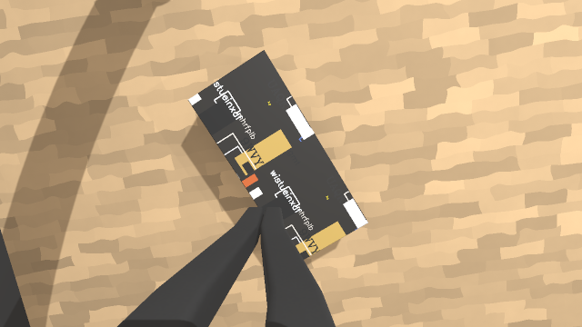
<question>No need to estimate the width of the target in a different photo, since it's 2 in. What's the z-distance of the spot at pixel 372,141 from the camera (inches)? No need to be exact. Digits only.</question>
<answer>13</answer>
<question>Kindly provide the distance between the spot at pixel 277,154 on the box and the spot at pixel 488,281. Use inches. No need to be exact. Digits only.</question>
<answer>13</answer>
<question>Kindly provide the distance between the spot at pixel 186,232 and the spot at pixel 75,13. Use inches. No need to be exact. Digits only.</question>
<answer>12</answer>
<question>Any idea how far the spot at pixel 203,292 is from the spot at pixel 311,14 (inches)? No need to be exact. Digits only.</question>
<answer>13</answer>
